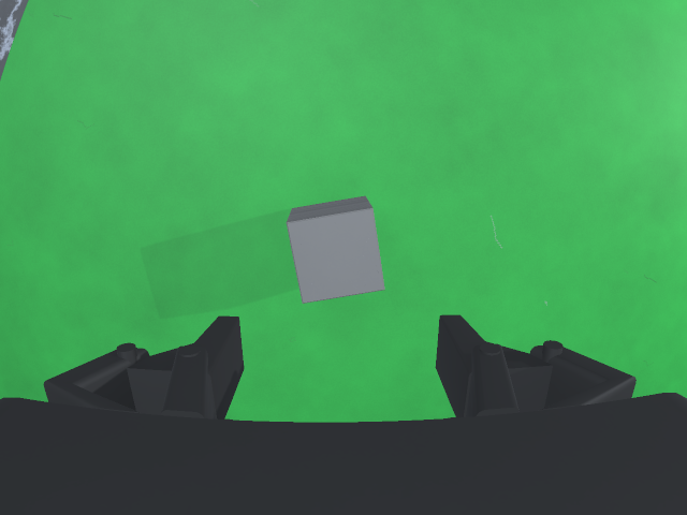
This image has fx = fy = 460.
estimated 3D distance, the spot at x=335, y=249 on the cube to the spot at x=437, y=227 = 2.7 inches
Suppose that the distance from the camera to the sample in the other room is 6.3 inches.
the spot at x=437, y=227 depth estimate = 9.7 inches
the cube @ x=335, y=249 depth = 8.1 inches
